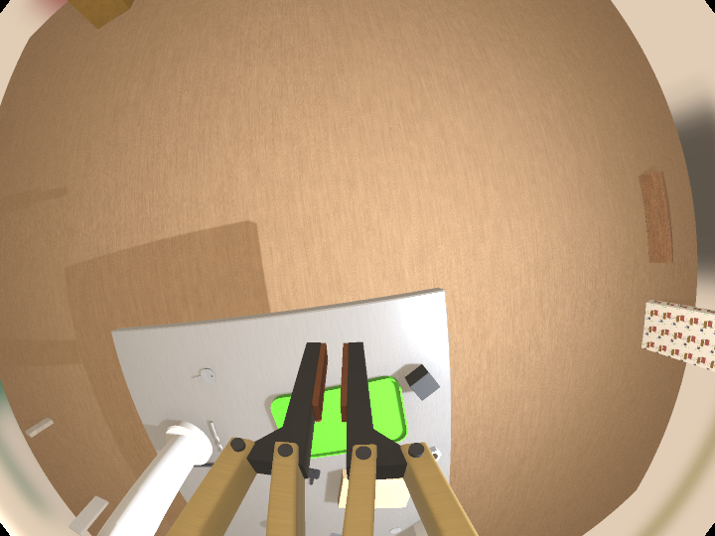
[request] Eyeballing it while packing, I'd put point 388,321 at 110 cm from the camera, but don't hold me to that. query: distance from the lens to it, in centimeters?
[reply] 36.3 cm
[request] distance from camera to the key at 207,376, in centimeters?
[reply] 34.5 cm
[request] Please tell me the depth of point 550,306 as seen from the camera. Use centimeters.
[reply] 127.8 cm
